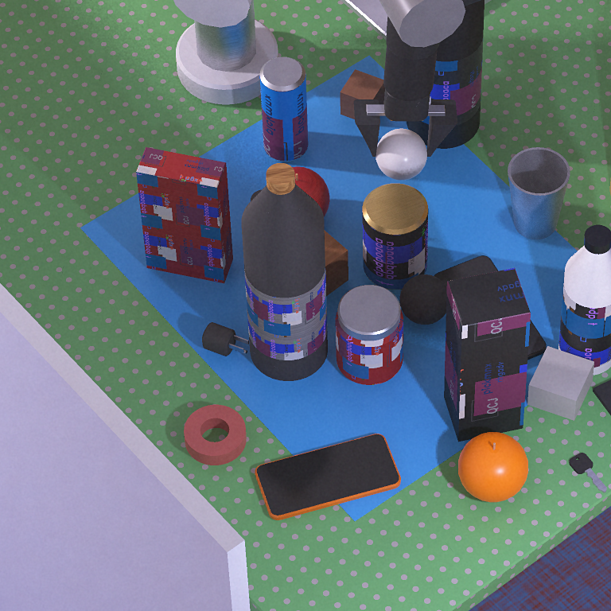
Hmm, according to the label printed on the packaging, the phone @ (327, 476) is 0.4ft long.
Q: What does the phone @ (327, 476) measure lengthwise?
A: 0.4ft.
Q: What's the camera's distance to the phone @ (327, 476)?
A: Depth: 8.3ft.
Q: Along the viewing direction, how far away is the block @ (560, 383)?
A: The depth is 8.4ft.
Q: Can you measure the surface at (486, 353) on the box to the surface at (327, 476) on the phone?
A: 0.6ft
